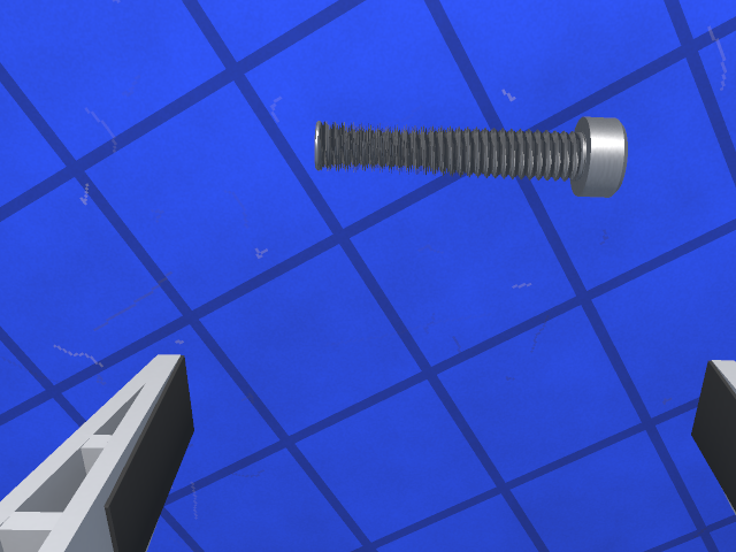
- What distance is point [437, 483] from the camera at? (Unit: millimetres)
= 222
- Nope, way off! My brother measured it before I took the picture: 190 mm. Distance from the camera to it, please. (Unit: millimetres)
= 190
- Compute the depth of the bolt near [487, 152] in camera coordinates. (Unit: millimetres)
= 140
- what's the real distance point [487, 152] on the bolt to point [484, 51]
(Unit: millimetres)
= 21
